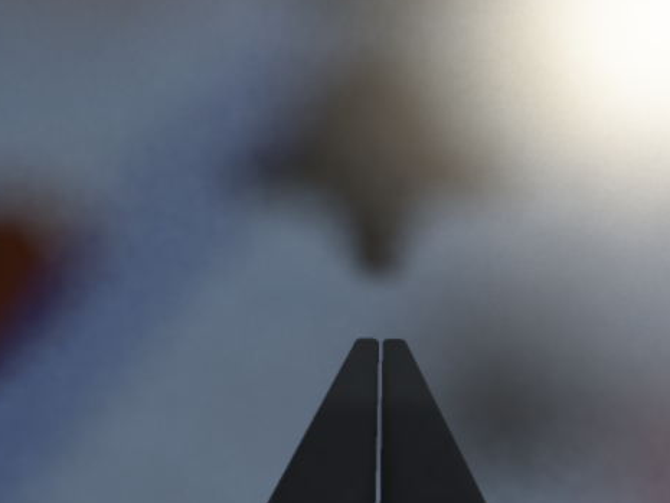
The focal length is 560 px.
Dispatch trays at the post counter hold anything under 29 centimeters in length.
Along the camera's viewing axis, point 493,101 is 9 centimeters out.
